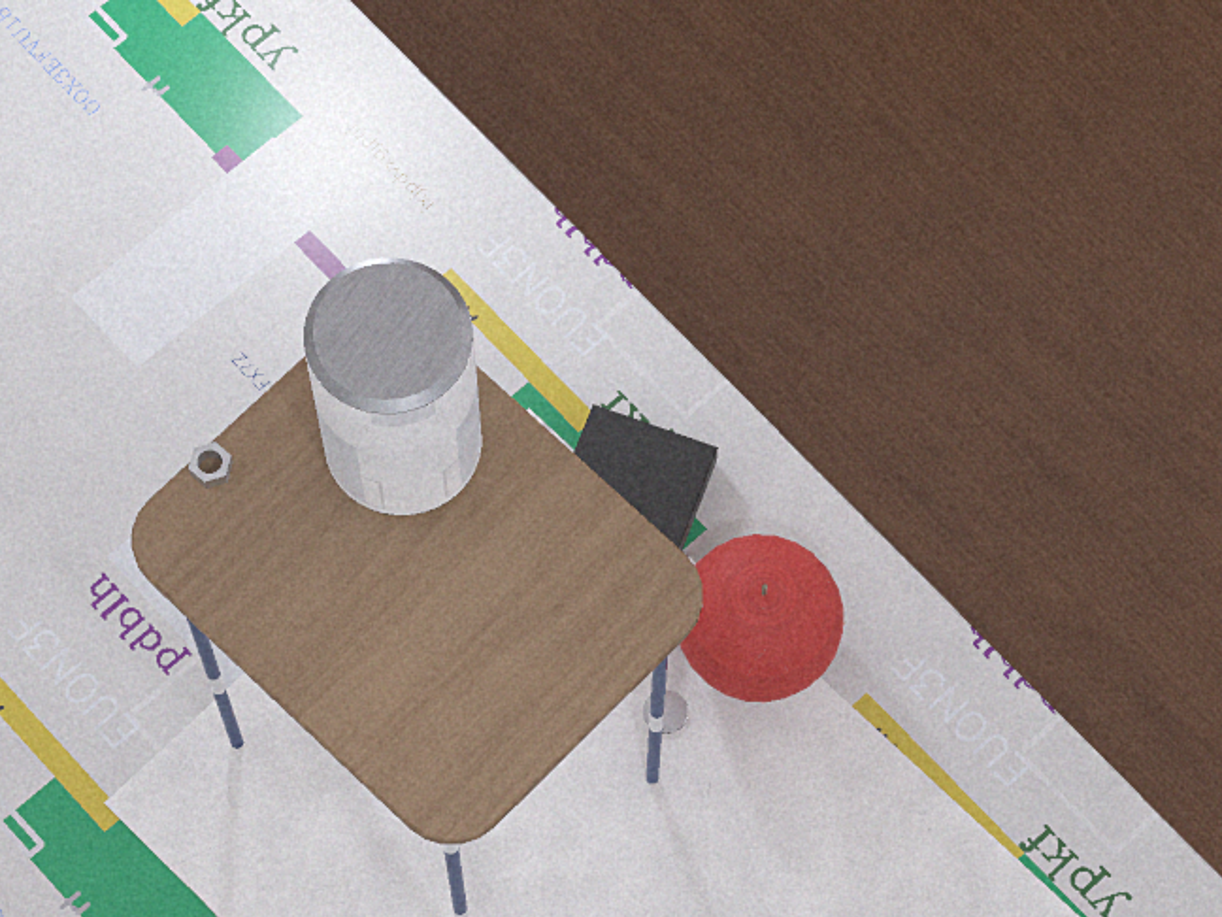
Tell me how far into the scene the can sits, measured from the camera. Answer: 4.3 ft, roughly.
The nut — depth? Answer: The nut sits about 4.6 ft away.
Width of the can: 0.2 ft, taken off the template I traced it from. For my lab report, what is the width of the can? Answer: 0.2 ft
